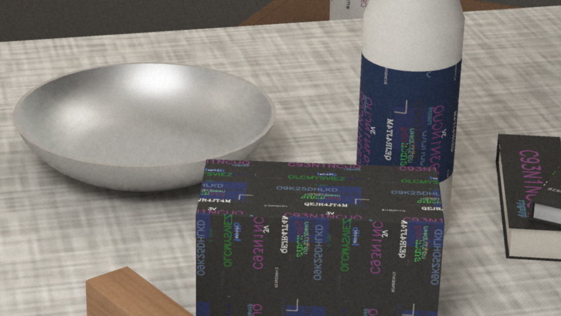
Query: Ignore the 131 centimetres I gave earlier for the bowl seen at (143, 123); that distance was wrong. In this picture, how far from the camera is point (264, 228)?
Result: 81 centimetres
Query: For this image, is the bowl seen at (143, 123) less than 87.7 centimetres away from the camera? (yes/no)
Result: No
